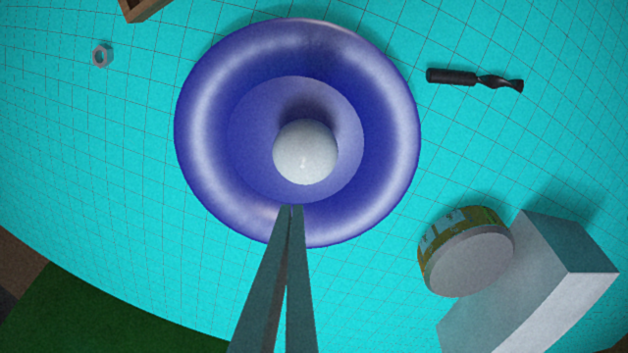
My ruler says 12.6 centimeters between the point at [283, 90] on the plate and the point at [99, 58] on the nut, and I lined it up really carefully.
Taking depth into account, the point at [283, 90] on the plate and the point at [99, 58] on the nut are 12.6 centimeters apart.
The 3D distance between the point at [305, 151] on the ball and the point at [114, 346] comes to 49.1 centimeters.
